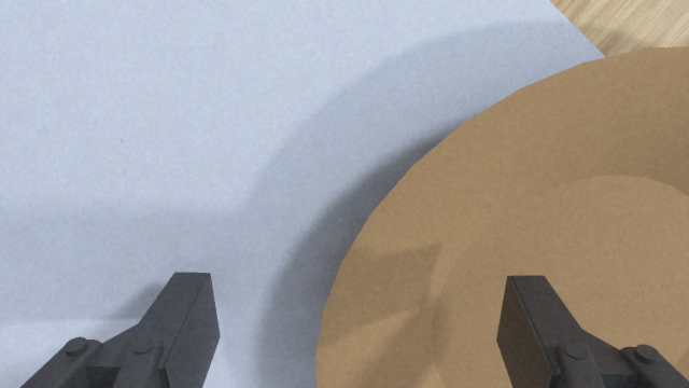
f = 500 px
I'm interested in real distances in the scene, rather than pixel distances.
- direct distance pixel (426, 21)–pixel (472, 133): 3.3 cm
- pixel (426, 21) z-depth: 13 cm
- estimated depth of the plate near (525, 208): 15.2 cm
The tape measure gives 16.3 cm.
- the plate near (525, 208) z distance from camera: 16.3 cm
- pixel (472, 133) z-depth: 13.2 cm
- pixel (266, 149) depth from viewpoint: 14.8 cm
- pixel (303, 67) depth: 14 cm
